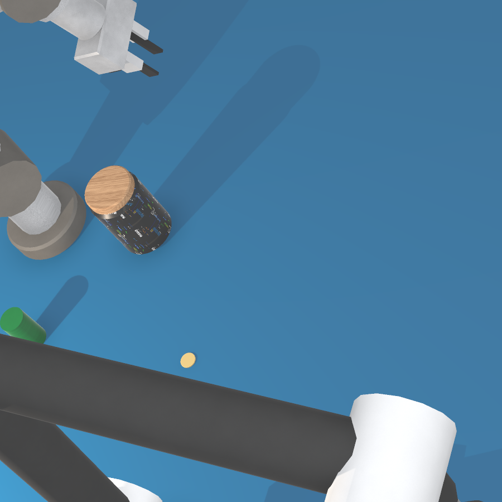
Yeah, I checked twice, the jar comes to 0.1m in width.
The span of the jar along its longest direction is 0.18m.
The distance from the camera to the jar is 2.42m.
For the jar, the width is 0.1m.
